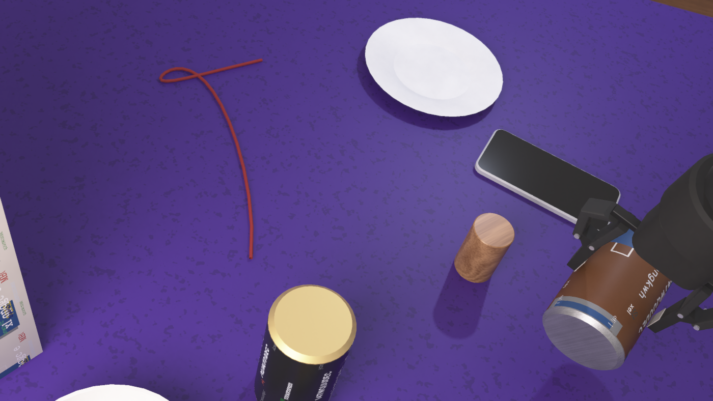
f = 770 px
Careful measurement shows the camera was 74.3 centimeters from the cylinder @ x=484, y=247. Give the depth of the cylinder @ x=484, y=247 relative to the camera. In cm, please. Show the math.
Depth ~ 74.3 cm, as given
No estimate is needed, so the answer is 74.3 cm.
